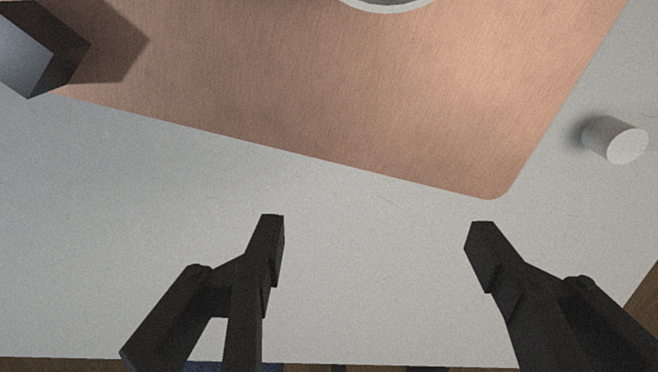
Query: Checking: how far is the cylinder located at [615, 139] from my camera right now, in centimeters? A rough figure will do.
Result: 23 centimetres
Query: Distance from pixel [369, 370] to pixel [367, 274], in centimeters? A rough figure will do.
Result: 187 centimetres
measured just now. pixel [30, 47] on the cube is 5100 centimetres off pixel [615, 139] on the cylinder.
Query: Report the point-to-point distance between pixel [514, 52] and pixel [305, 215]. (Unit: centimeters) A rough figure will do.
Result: 19 centimetres
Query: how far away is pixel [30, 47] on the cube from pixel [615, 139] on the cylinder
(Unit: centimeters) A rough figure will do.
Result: Roughly 36 centimetres. The 5100 centimetres figure must have the wrong number or unit.
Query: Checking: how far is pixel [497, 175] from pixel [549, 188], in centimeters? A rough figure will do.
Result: 5 centimetres
